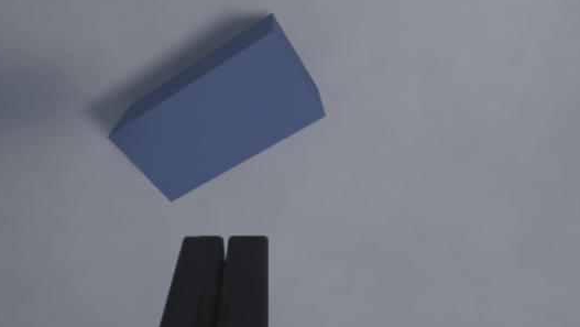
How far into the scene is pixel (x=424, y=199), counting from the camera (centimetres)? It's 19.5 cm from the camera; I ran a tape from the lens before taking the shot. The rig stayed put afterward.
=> 19.5
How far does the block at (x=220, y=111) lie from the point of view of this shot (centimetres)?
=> 13.7
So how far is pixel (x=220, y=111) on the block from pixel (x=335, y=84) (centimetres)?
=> 5
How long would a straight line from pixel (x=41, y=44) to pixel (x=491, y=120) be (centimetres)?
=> 18.2
